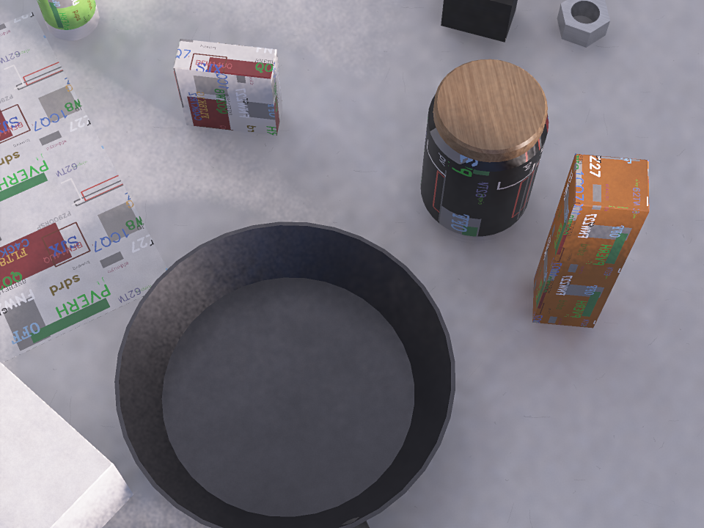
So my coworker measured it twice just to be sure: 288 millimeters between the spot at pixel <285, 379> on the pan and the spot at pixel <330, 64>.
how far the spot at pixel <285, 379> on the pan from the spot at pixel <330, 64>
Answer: Straight-line distance, the spot at pixel <285, 379> on the pan to the spot at pixel <330, 64>: 288 millimeters.
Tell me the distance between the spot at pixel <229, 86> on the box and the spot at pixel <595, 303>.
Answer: The 3D distance between the spot at pixel <229, 86> on the box and the spot at pixel <595, 303> comes to 325 millimeters.
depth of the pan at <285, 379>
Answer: The distance from the camera to the pan at <285, 379> is 849 millimeters.
